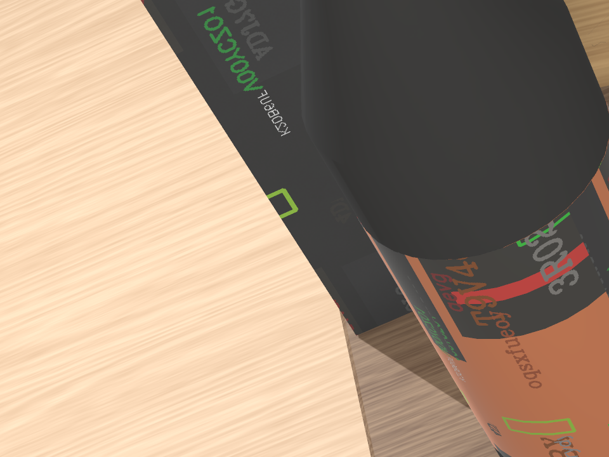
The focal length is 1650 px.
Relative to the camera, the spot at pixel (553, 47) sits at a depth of 16.4 inches.
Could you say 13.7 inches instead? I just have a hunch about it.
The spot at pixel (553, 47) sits 16.4 inches from the camera.
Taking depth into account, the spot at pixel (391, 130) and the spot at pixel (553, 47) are 1.8 inches apart.
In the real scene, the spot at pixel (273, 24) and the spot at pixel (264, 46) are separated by 0.4 inches, point to point.
